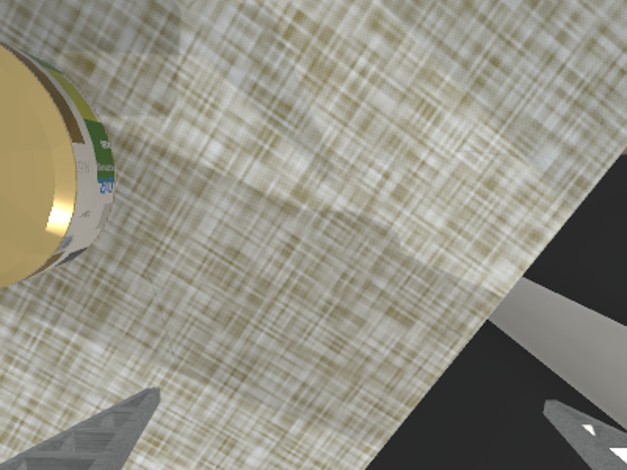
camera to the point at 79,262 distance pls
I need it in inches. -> 6.3 inches
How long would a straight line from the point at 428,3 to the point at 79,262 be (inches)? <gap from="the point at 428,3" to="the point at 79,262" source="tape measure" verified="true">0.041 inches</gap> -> Roughly 6.6 inches. The 0.041 inches figure must have the wrong number or unit.
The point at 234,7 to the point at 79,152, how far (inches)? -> 3 inches
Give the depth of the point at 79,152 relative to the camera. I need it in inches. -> 5 inches
